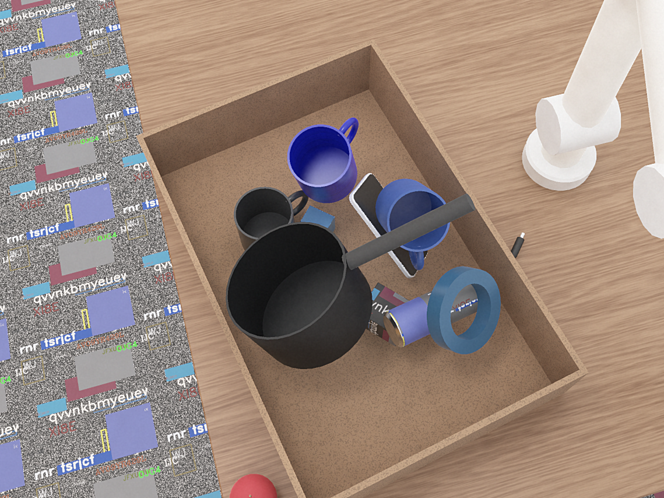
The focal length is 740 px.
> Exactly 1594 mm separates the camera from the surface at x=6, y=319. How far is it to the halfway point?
797 mm.
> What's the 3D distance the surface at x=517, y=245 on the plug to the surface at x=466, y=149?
~148 mm.
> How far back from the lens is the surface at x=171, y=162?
~925 mm.
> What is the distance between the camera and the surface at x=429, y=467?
~793 mm.
